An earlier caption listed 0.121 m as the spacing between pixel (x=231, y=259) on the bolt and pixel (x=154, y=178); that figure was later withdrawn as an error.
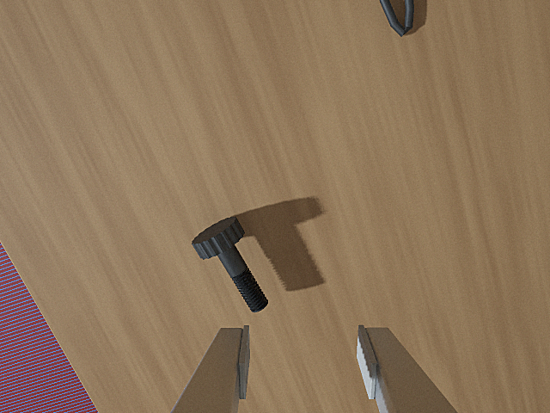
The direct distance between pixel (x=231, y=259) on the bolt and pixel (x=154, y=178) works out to 0.054 m.
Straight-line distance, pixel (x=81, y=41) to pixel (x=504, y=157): 0.199 m.
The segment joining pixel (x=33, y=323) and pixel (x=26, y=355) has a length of 0.129 m.
